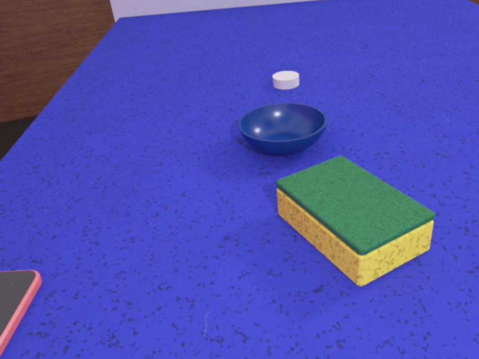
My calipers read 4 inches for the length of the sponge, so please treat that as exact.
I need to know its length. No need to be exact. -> 4 inches.
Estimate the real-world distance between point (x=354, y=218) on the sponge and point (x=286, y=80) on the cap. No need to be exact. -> About 12 inches.
